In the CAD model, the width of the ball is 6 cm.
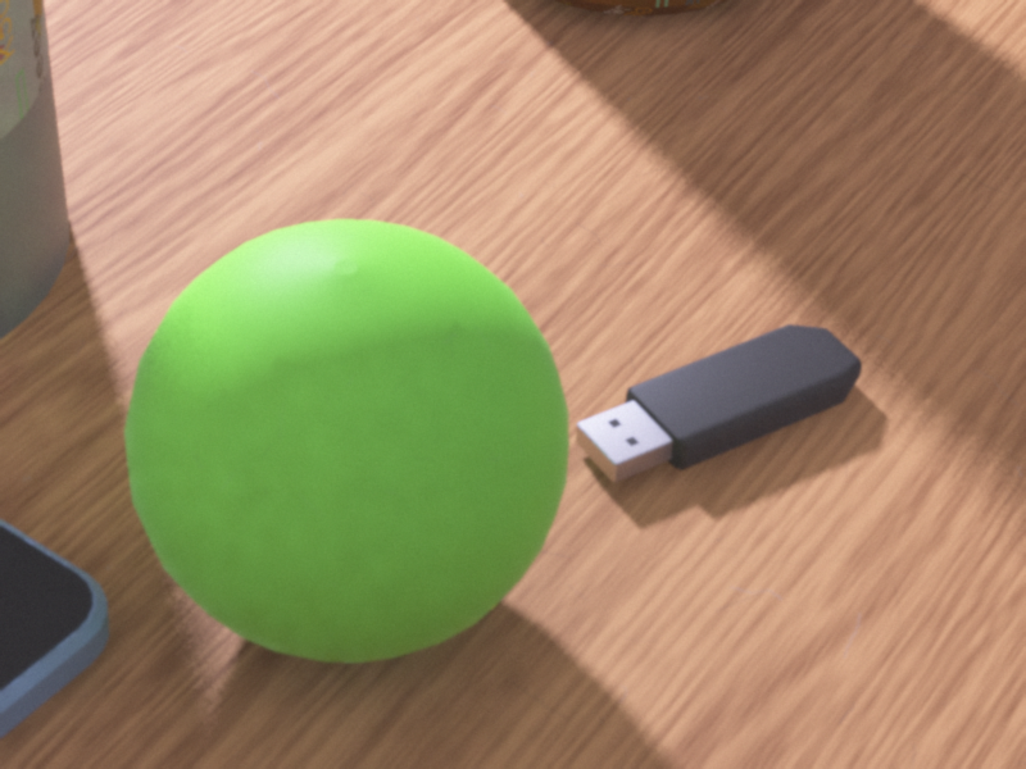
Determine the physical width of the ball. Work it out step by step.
Physical size = 6.0 cm (given)
So the width is 6.0 cm.
